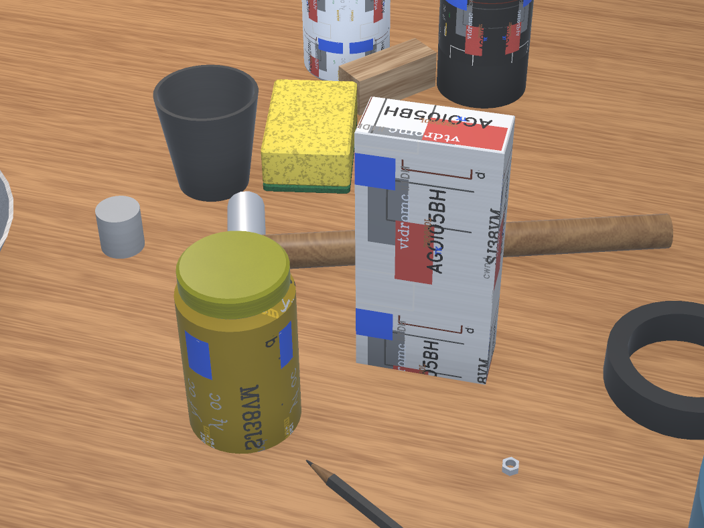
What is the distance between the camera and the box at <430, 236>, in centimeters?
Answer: about 76 cm
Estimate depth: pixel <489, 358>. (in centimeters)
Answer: about 82.1 cm
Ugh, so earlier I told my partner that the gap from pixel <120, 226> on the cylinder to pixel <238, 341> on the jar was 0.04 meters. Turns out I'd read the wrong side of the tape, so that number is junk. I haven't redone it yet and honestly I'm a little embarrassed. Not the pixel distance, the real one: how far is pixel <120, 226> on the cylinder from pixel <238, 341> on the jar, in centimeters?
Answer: about 22.6 cm
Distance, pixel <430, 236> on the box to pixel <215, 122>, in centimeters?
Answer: about 23 cm
